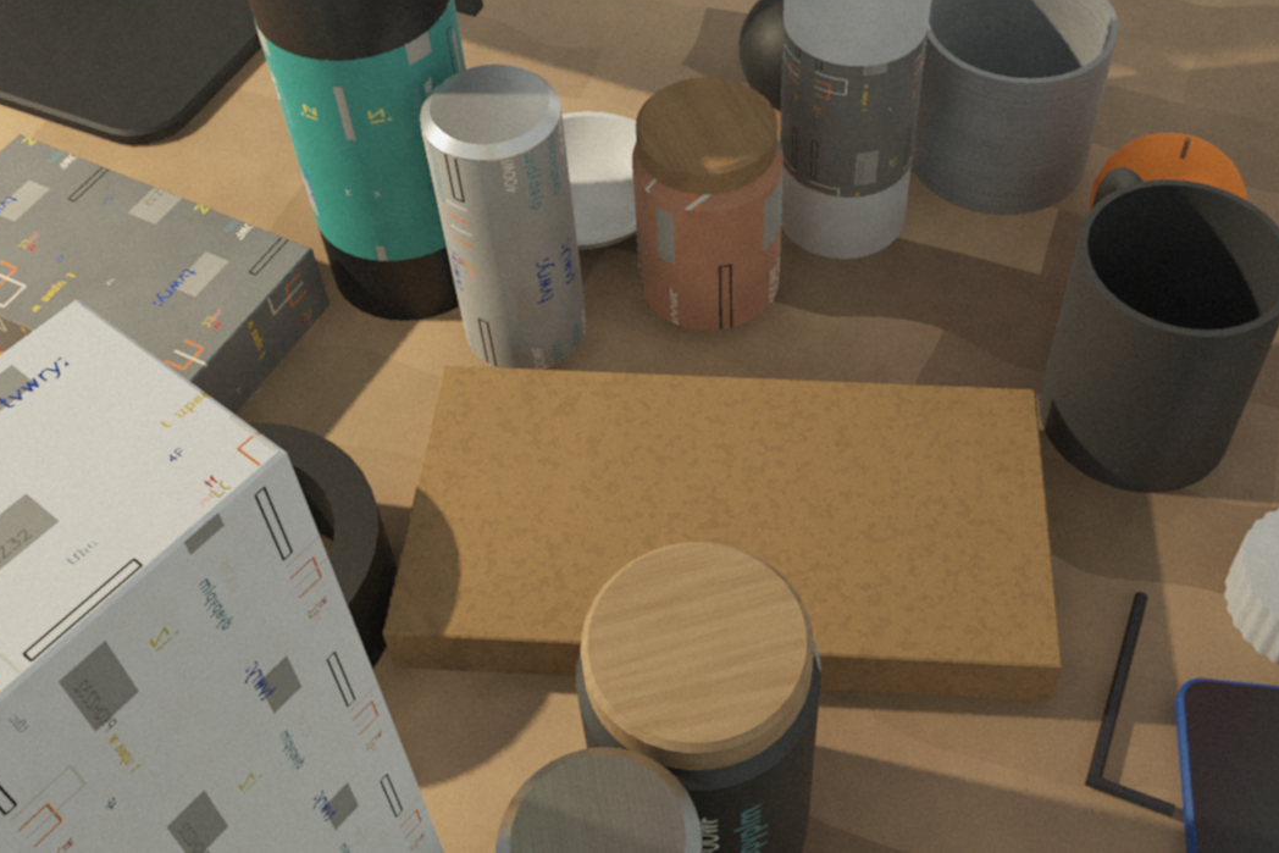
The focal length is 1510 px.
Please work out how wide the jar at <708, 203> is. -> ~60 mm
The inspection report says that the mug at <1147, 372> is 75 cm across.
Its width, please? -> About 75 mm, going by the photo. Is 75 cm a typo?
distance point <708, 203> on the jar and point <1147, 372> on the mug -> ~181 mm
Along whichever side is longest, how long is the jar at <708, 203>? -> ~110 mm
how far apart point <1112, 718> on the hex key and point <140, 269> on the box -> ~433 mm
